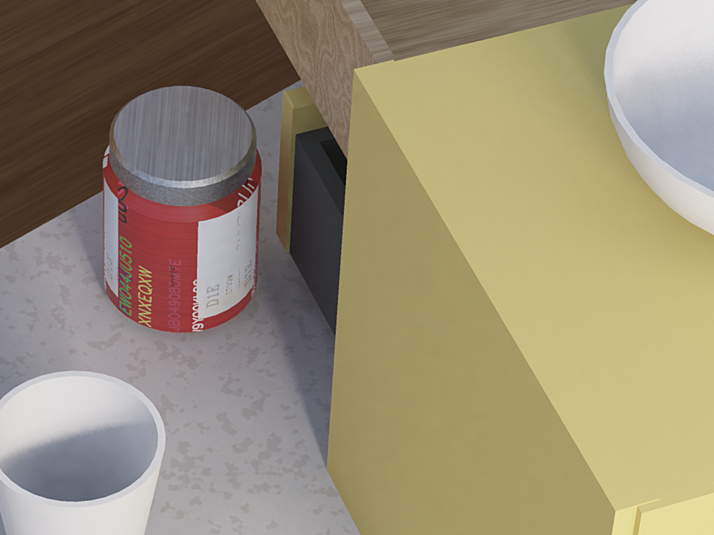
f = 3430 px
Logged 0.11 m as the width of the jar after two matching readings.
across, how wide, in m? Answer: 0.11 m
